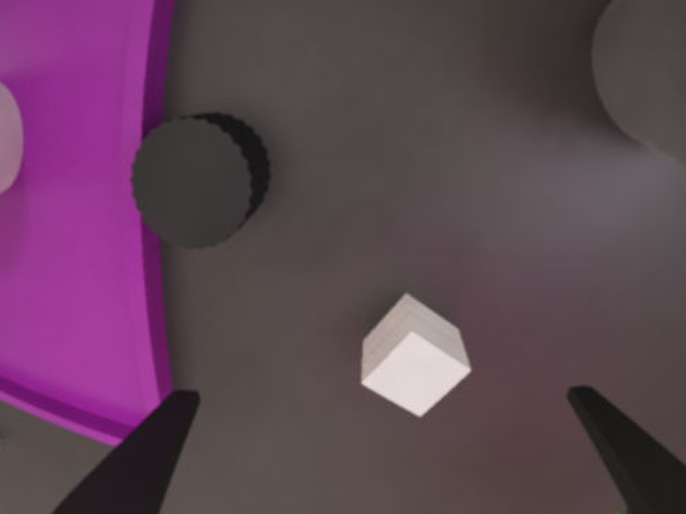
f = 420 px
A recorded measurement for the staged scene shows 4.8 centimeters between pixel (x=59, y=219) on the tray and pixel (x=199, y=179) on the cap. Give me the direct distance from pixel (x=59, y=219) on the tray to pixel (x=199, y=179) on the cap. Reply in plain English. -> Straight line: 4.8 centimeters.
